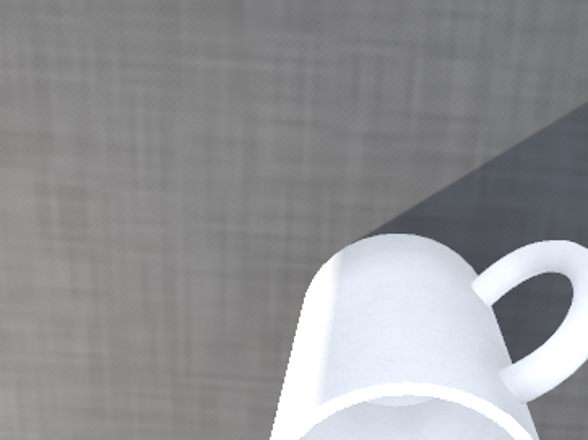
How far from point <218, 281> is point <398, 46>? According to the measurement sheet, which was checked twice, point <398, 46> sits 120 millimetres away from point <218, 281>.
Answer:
120 millimetres
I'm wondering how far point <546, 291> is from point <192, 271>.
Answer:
147 millimetres
